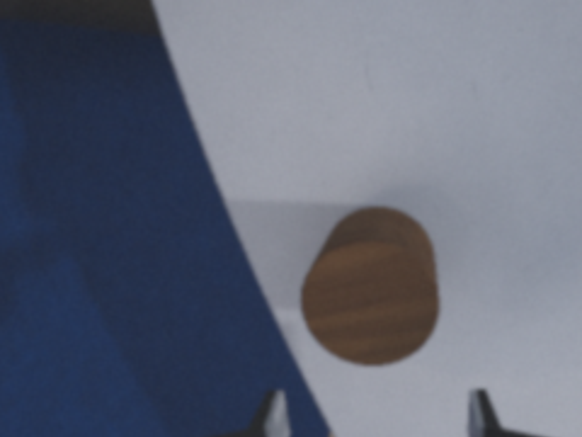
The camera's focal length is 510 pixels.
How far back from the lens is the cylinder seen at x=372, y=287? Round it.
roughly 17 cm
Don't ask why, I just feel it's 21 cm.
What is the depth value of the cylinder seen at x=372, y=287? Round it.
roughly 17 cm
